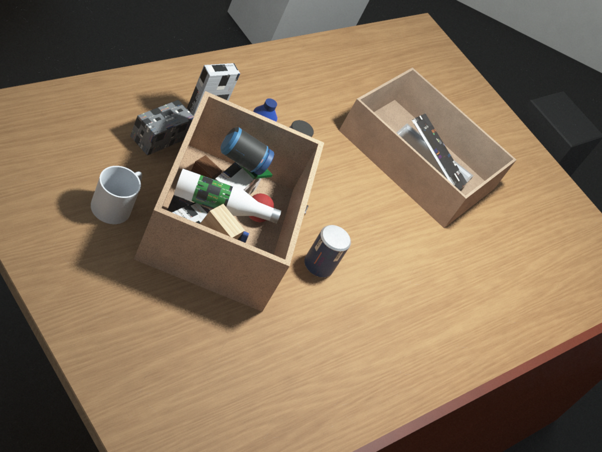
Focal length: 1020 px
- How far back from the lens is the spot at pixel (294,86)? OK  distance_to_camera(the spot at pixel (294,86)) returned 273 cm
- 273 cm
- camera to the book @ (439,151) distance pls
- about 261 cm
